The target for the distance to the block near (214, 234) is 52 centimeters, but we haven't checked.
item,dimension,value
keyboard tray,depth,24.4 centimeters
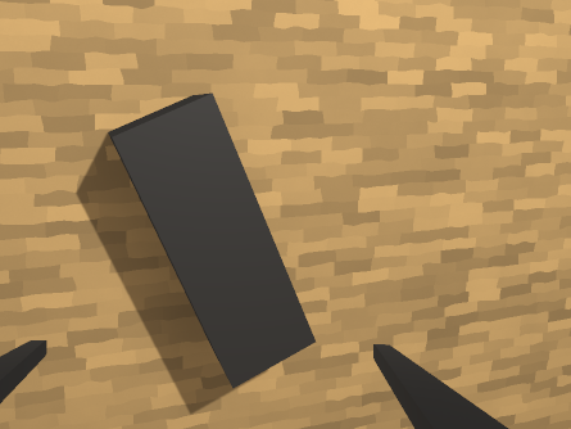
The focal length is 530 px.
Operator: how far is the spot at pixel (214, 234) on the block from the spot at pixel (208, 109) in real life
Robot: around 6.2 centimeters
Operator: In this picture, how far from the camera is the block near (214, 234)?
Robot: around 26.3 centimeters
